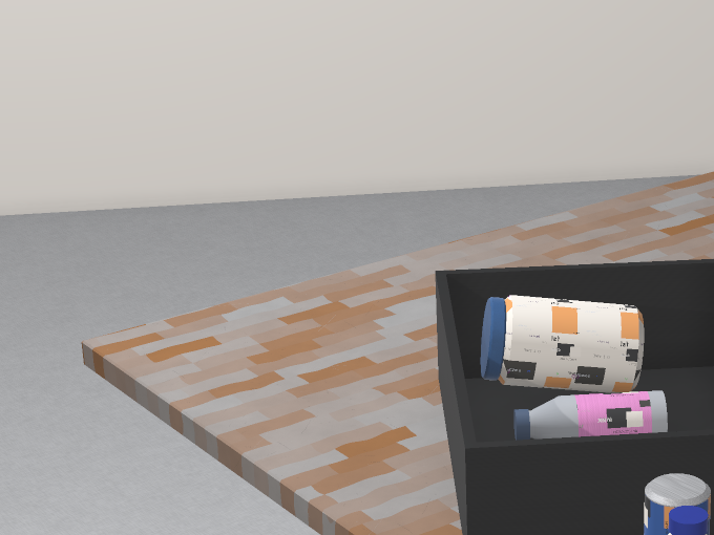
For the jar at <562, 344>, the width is 0.08 m.
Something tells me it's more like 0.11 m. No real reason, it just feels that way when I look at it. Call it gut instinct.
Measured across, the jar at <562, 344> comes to 0.08 m.
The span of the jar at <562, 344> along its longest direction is 0.15 m.
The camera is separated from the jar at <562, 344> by 2.01 m.
